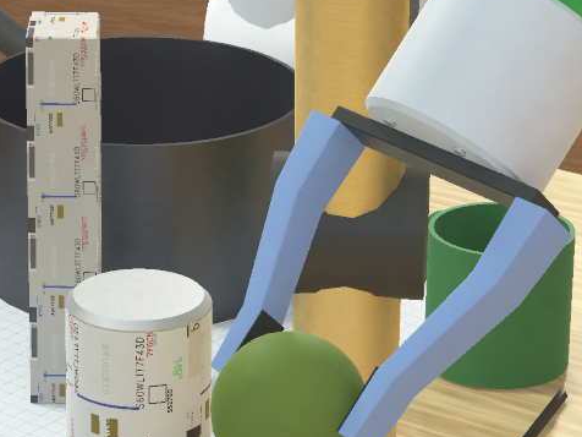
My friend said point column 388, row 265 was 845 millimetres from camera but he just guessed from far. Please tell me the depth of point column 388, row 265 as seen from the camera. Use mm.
1412 millimetres, roughly.

